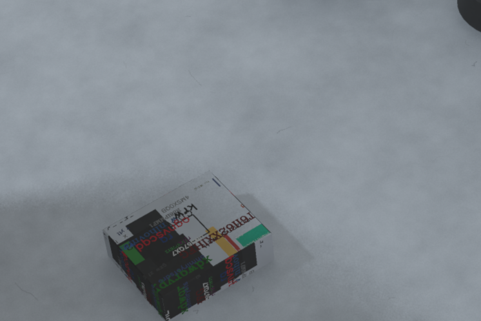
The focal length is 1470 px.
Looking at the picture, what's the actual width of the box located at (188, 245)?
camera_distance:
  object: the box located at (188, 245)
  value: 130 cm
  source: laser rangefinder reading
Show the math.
Distance from the camera ~ 130.0 cm (as stated)
Opposite edges: (129, 280), (247, 209)
Apparent size = sqrt((247 - 129)**2 + (280 - 209)**2) = 138 px
Real size = distance from the camera * apparent size / focal length = 130.0 * 138 / 1470 = 12.2 cm
